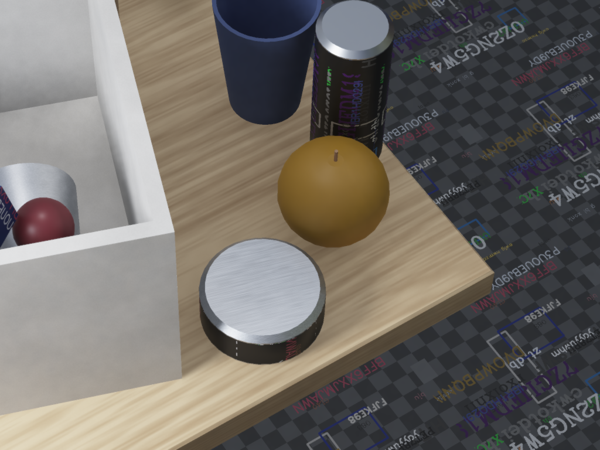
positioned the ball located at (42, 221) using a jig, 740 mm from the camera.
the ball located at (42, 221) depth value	740 mm
